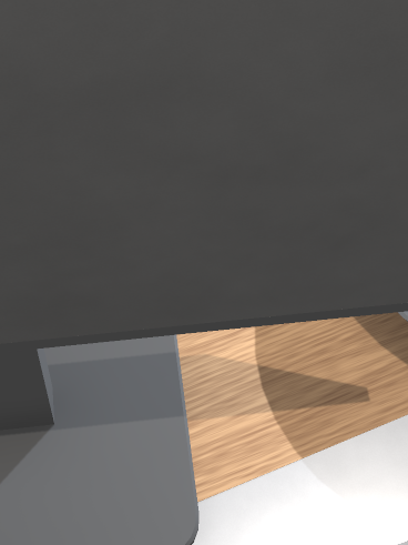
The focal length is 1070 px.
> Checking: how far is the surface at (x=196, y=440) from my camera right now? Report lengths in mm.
~682 mm
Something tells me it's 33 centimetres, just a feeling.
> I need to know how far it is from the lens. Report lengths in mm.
~682 mm
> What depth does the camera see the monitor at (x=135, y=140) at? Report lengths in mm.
~414 mm
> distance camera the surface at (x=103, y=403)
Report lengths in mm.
~682 mm
